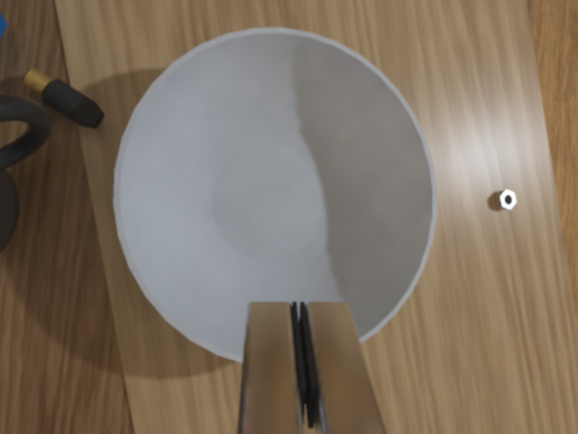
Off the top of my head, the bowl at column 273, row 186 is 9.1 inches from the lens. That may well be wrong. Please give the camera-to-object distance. ~10.8 inches.
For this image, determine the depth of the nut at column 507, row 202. ~13.2 inches.
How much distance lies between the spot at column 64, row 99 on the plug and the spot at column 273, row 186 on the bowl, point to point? ~5 inches.
